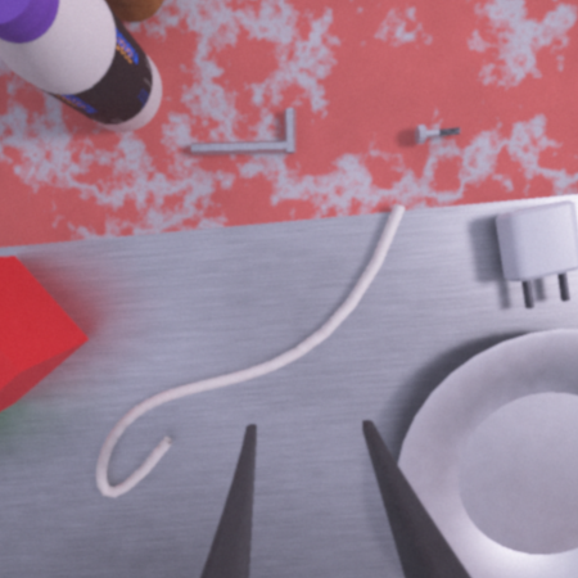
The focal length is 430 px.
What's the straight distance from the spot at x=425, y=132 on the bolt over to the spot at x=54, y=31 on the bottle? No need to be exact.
17 cm.
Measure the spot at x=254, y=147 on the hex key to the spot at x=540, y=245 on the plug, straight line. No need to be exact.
16 cm.
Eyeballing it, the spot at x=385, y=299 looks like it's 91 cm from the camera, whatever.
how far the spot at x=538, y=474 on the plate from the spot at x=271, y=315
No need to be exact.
18 cm.
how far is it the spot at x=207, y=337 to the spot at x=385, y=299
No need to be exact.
10 cm.
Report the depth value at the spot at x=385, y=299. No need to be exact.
24 cm.
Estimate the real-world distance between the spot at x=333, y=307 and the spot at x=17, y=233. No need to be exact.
19 cm.
